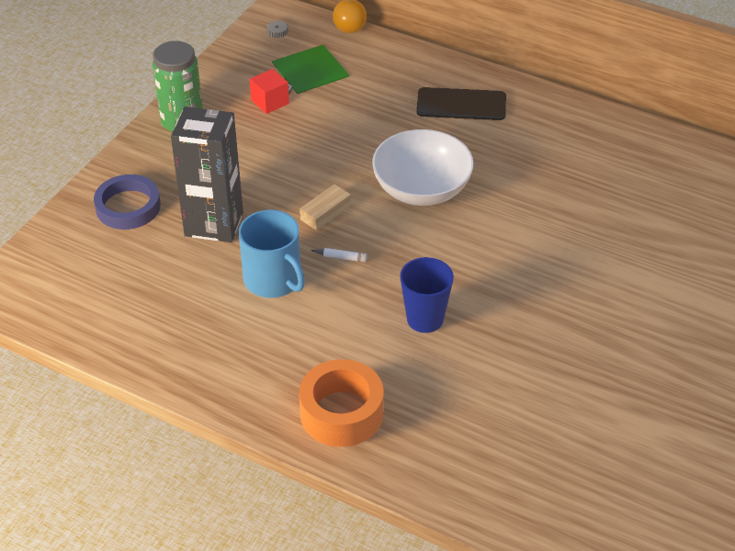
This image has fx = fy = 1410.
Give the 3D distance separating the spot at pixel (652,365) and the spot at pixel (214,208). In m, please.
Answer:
About 0.68 m.
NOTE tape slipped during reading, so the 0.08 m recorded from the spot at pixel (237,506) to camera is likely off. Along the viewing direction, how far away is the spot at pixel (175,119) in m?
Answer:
I'd estimate 2.31 m.
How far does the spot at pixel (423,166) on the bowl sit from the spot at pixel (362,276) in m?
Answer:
They're about 0.26 m apart.
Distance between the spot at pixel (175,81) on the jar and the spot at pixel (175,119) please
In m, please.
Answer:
Roughly 0.08 m.
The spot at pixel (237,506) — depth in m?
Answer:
Roughly 2.63 m from the viewpoint.
